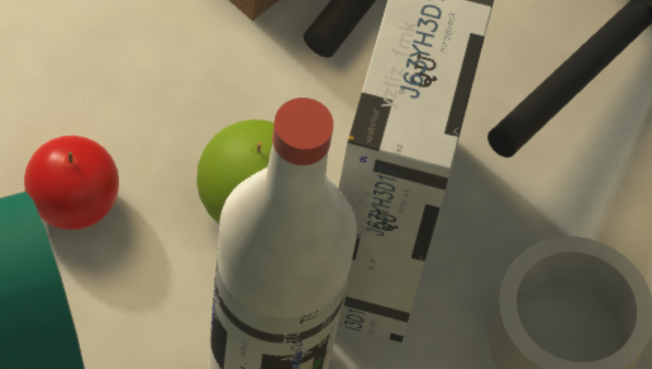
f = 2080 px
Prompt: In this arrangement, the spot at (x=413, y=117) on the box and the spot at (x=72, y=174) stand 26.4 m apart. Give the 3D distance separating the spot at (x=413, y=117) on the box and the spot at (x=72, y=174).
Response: Roughly 26.4 cm. The 26.4 m figure must have the wrong number or unit.

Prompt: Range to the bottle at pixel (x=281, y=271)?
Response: 112.4 cm

